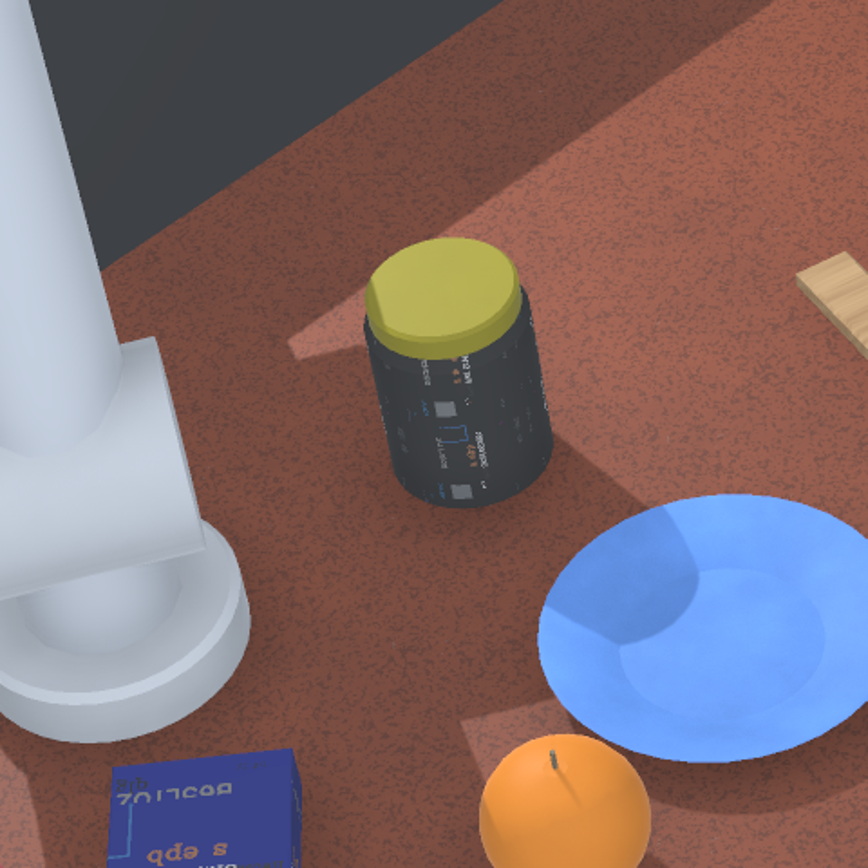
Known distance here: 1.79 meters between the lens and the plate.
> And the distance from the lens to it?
1.79 meters
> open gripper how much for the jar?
0.08 meters
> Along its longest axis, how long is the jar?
0.13 meters
